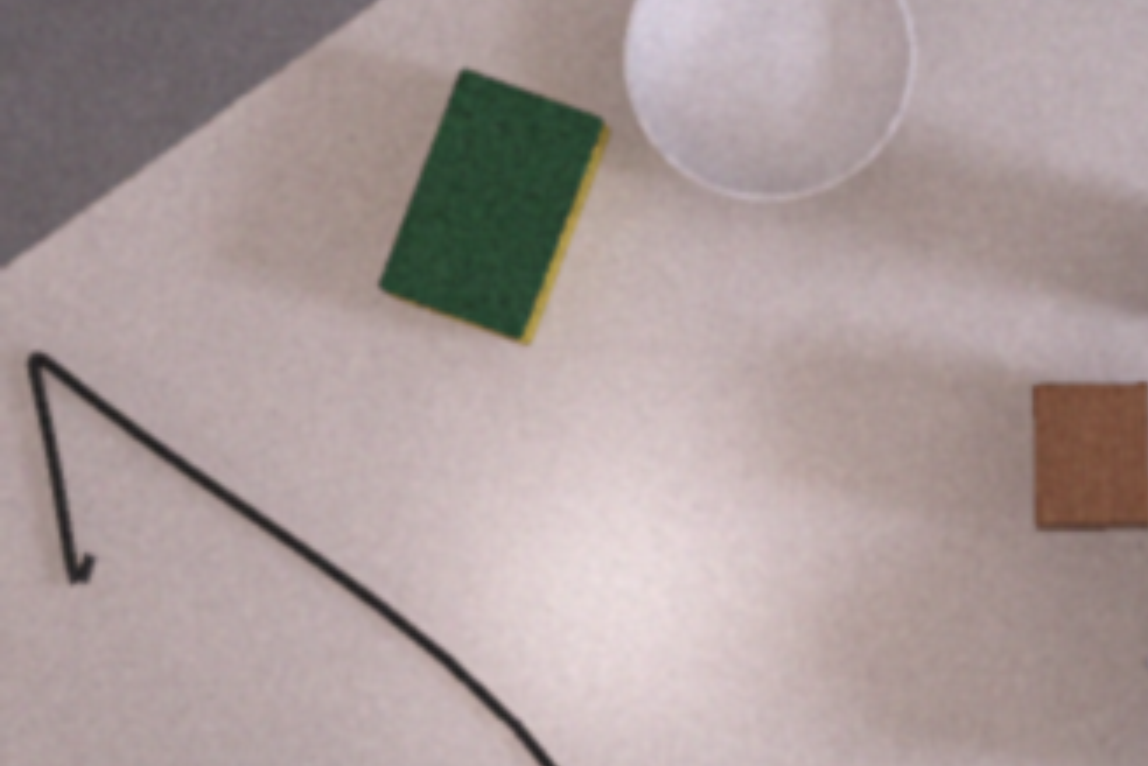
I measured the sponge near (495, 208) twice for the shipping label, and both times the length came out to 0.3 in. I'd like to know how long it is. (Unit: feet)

It looks closer to 0.3 feet, so I'd double-check that 0.3 in.

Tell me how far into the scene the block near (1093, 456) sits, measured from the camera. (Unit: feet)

7.3 feet

